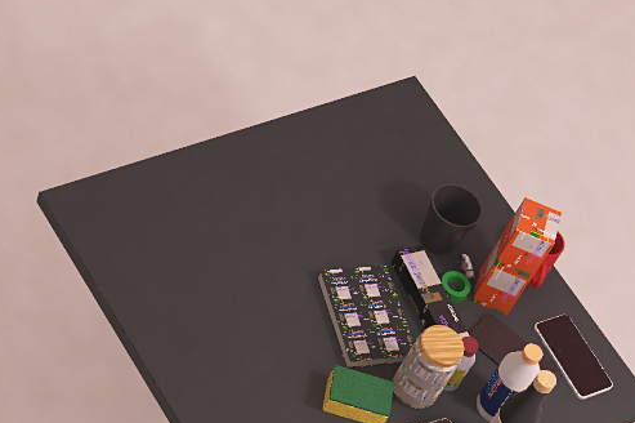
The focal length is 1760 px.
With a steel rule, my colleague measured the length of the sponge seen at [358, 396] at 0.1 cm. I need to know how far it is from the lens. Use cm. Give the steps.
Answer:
0.1 cm can't be right, so I'll go by the picture.
Real size ≈ 10.4 cm
Opposite edges: (327, 387), (391, 405)
Size in pixels = √((391 − 327)² + (405 − 387)²) = 66 px
Depth = focal length × real size ÷ size in pixels = 1760 × 10.4 ÷ 66 = 277.3 cm
